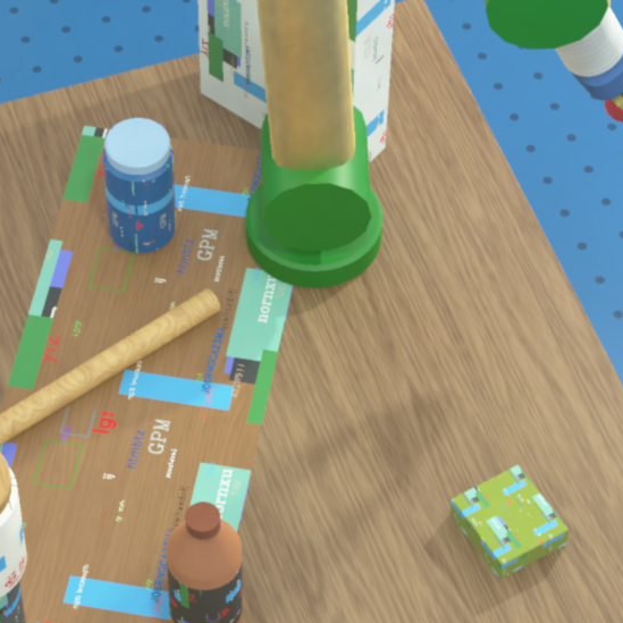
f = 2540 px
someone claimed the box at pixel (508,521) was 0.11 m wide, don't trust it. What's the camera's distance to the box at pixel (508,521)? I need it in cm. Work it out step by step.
Actual size ≈ 7.8 cm
Opposite edges: (475, 546), (542, 496)
Size in pixels = √((542 - 475)² + (546 - 496)²) = 84 px
Depth = focal length × actual size / size in pixels = 2540 × 7.8 / 84 = 235.9 cm
